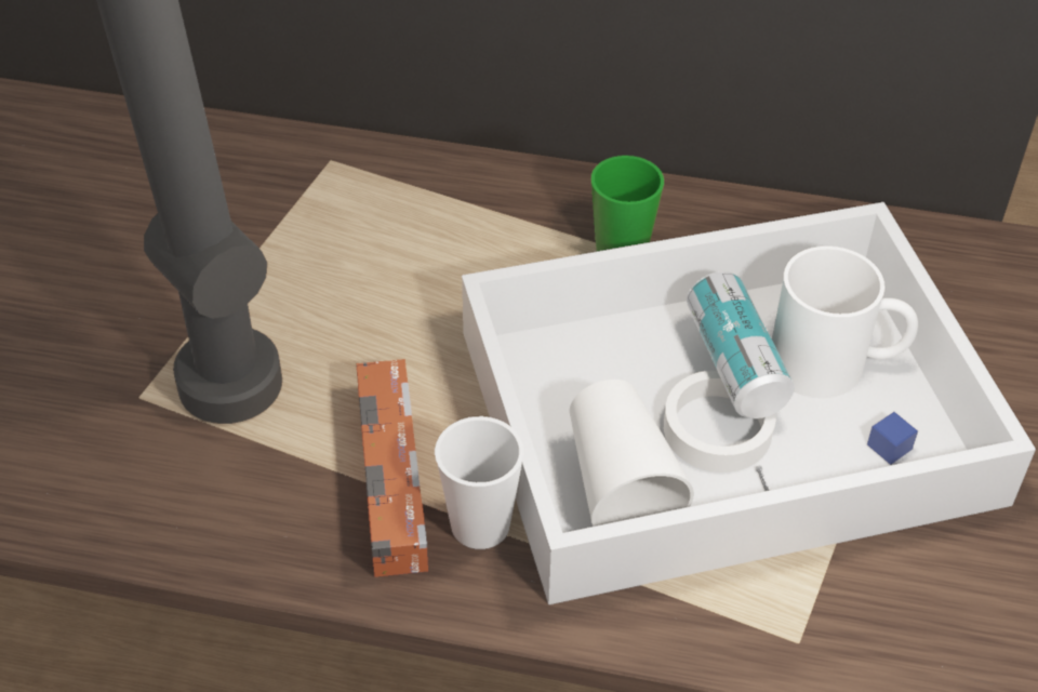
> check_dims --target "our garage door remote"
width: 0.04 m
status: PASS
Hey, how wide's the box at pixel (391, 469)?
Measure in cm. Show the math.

Depth ≈ 124.8 cm
Endpoints: (366, 470), (416, 465)
Apparent size = √((416 - 366)² + (470 - 465)²) = 50 px
Focal length ≈ 1530 px
Actual size = depth × apparent size / focal length = 124.8 × 50 / 1530 = 4.1 cm
